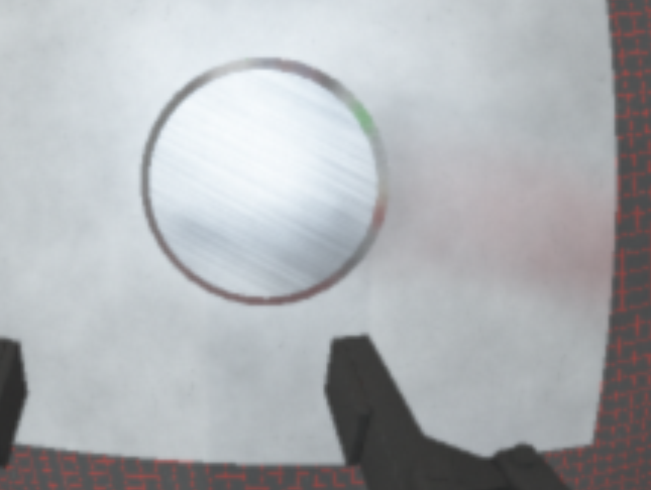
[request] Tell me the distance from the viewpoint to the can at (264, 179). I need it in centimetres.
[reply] 18.1 cm
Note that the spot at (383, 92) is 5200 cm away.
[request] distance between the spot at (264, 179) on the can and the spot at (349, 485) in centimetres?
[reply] 20.9 cm
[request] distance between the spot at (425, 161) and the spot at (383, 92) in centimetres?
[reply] 3.7 cm
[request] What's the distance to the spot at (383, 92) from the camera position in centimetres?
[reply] I think there's been a mix-up: it looks like 28.2 cm, not 5200 cm.
